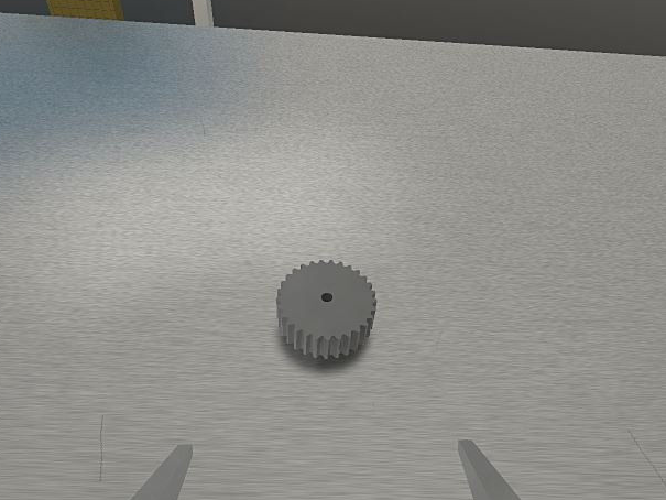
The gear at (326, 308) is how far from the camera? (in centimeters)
~23.3 cm
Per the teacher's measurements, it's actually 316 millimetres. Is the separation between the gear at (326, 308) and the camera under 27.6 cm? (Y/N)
N
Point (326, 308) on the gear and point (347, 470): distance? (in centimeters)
~9.4 cm
